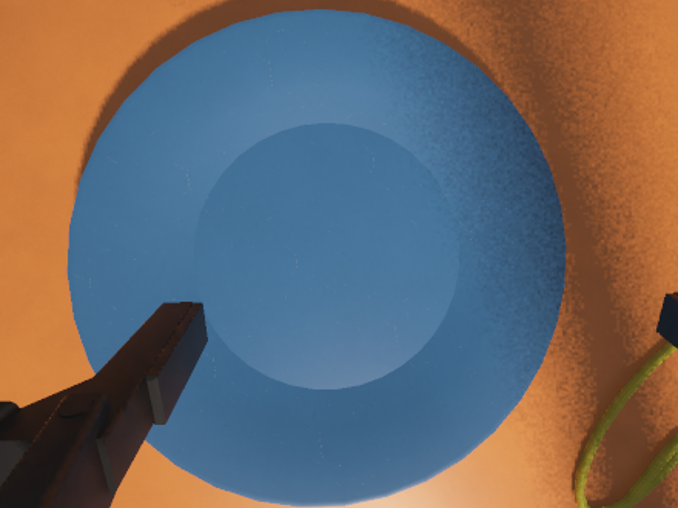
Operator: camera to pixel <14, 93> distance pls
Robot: It's 23 centimeters away.
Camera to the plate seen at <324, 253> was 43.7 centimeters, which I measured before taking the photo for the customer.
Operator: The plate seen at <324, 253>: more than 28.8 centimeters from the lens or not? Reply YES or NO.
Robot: YES.
